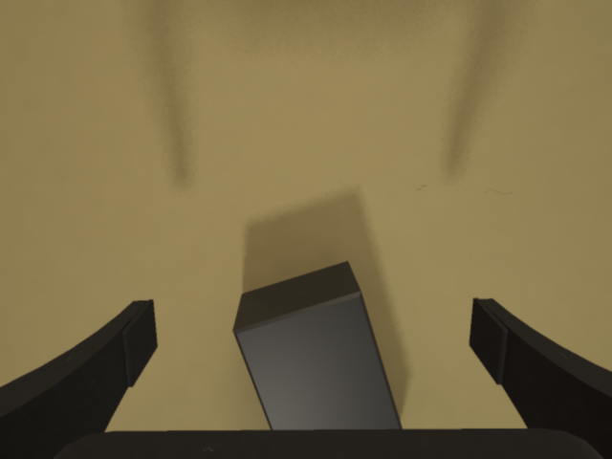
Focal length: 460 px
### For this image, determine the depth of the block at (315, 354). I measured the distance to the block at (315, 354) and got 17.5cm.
17.5cm from the camera.

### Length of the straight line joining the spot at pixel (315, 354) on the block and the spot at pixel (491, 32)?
I get 14.8cm.

